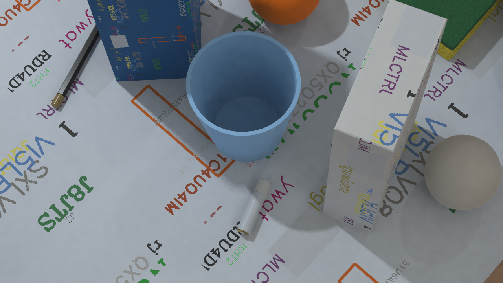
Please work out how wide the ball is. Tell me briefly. 55 mm
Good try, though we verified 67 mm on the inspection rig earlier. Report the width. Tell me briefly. 67 mm, going by the figure you gave.
